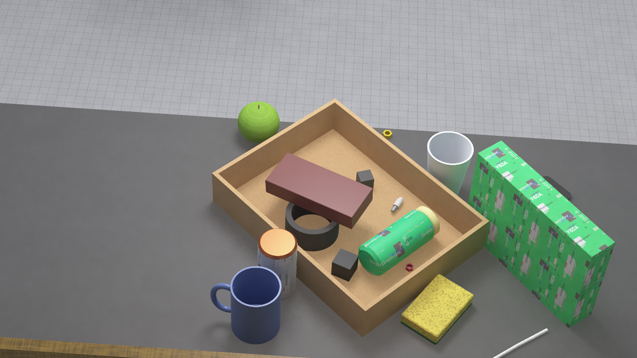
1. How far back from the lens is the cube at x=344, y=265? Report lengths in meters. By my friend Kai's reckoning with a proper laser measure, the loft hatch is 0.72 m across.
2.17 m
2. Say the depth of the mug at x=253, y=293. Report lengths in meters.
2.12 m
